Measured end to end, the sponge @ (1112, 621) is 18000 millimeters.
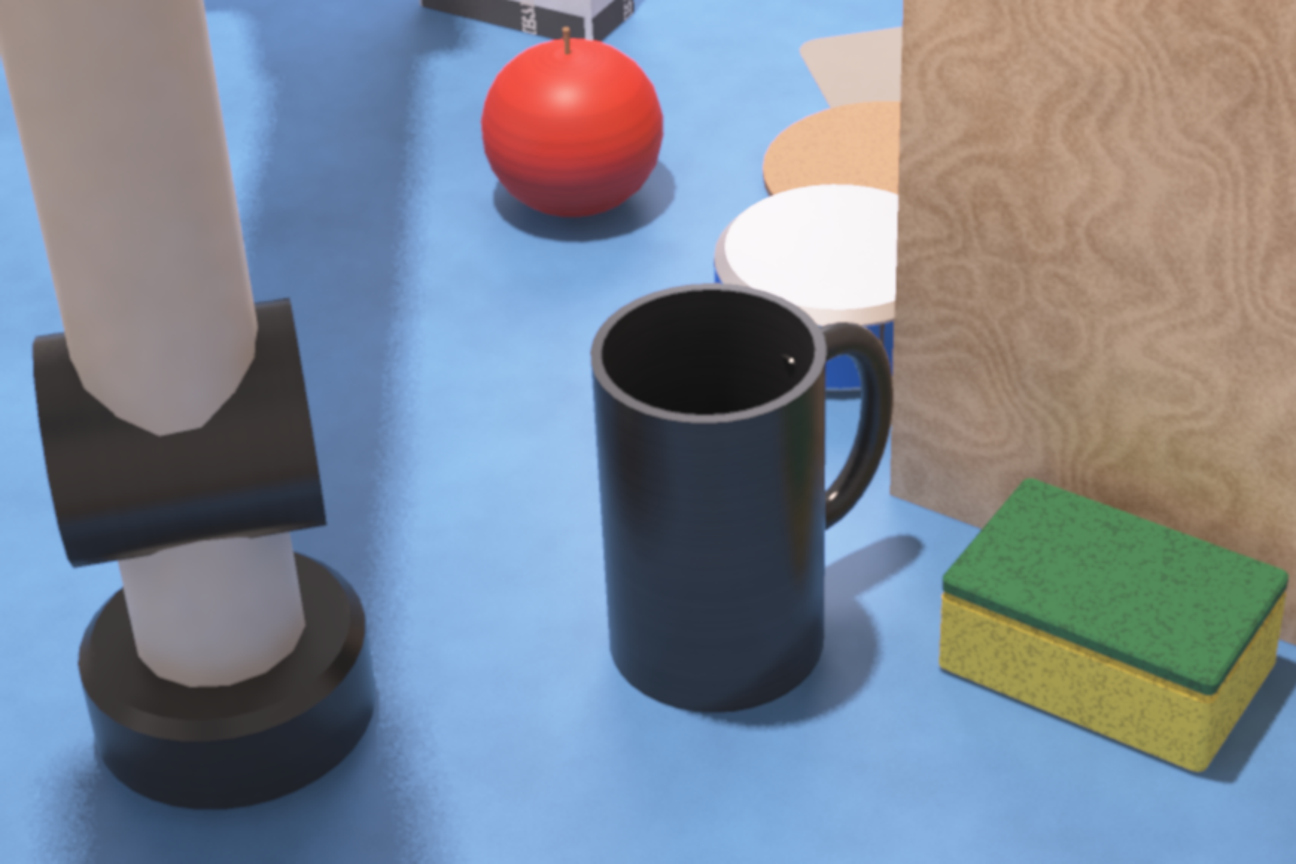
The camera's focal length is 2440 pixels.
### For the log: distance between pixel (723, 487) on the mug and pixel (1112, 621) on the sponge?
118 millimeters

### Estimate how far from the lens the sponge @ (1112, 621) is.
684 millimeters

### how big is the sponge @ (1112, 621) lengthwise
18000 millimeters can't be right. It looks like about 94 millimeters.

